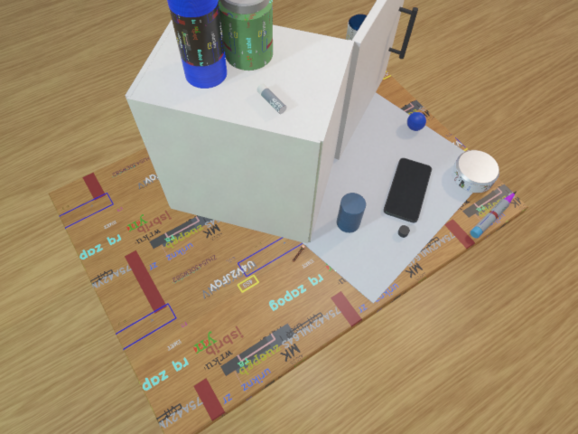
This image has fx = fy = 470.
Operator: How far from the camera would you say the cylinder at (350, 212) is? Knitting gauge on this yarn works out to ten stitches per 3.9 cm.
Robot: About 81.6 cm from the camera.
